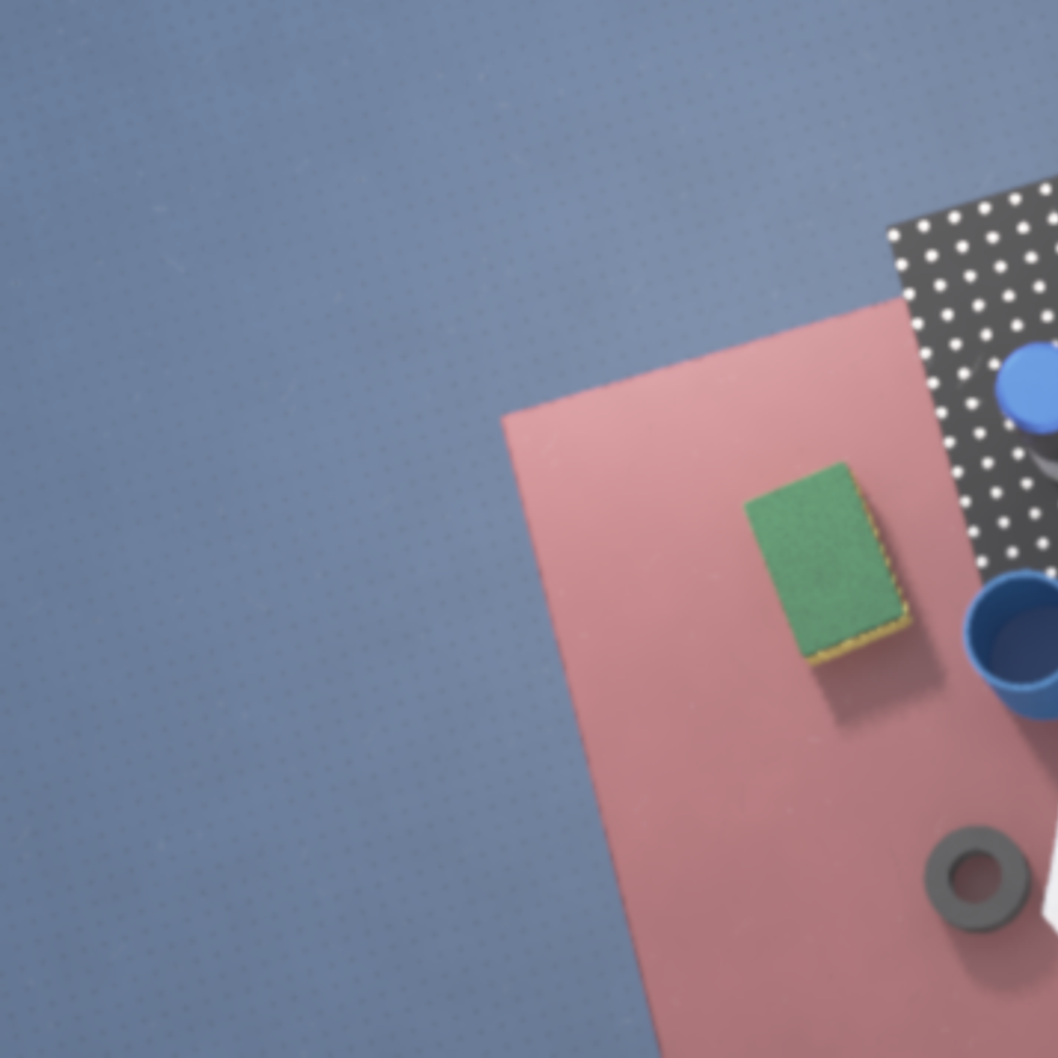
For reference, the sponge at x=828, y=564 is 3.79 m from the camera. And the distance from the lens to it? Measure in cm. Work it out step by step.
Distance from the camera ~ 379.0 cm (from the question)
So the depth is 379.0 cm.
